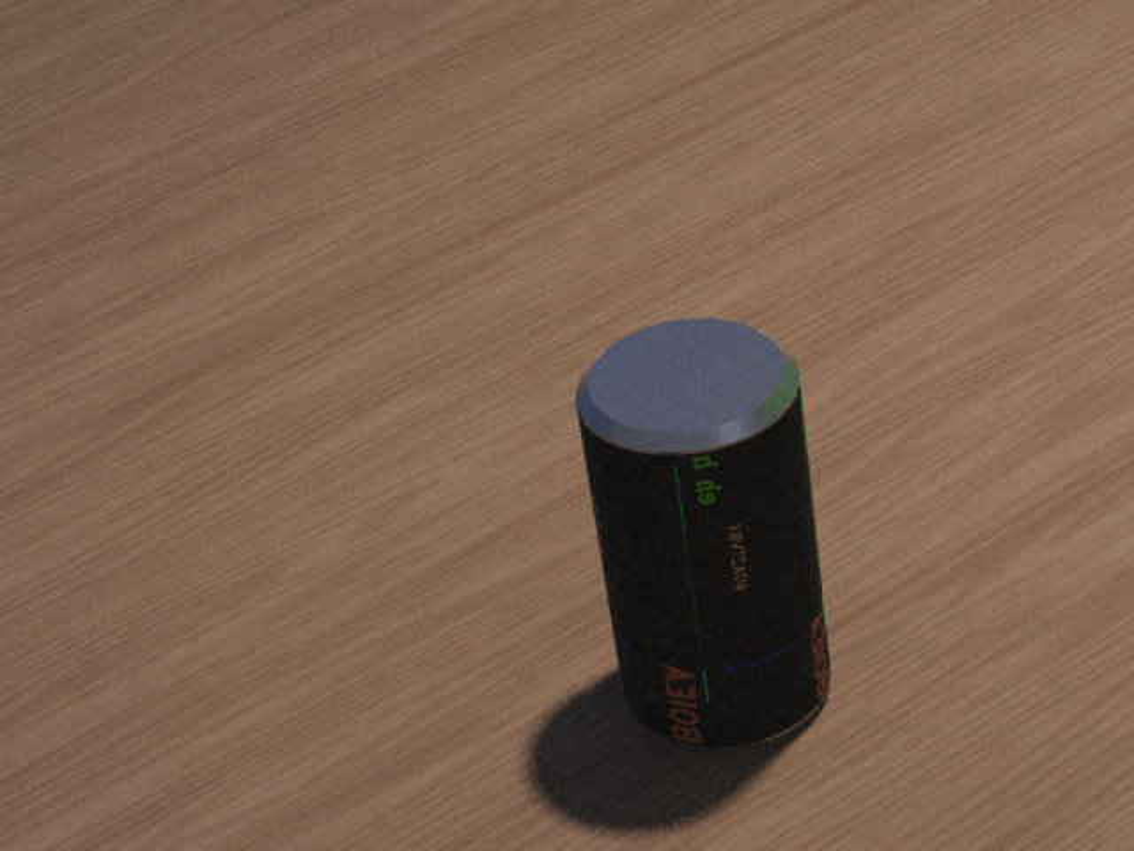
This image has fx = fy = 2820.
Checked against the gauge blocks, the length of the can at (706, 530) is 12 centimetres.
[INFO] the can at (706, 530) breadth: 5.8 centimetres
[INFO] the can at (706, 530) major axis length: 12 centimetres
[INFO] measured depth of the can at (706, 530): 73.5 centimetres
